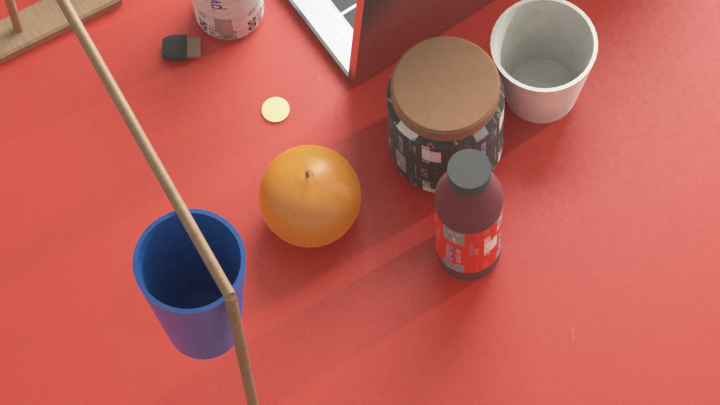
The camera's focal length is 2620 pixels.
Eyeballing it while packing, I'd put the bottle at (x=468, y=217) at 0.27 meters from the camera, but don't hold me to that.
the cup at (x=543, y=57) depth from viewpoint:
1.97 meters
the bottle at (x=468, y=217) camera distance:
1.81 meters
